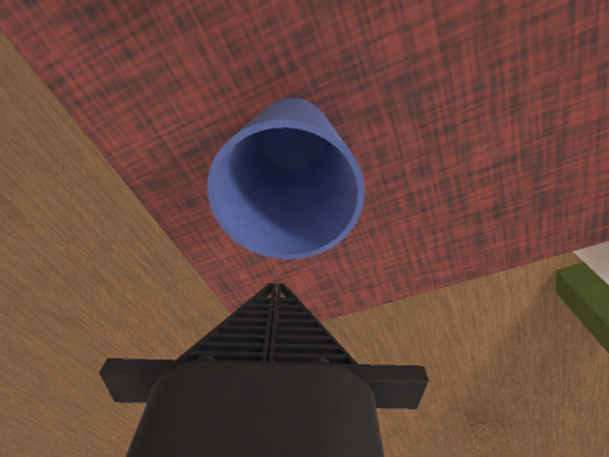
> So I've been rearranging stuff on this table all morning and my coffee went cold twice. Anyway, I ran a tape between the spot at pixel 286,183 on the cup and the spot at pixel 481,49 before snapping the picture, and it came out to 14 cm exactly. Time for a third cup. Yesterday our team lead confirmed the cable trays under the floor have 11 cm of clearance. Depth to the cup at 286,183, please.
22 cm
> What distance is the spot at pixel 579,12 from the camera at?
18 cm
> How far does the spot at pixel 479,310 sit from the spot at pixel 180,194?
144 cm
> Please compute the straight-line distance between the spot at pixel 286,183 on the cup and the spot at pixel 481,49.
14 cm
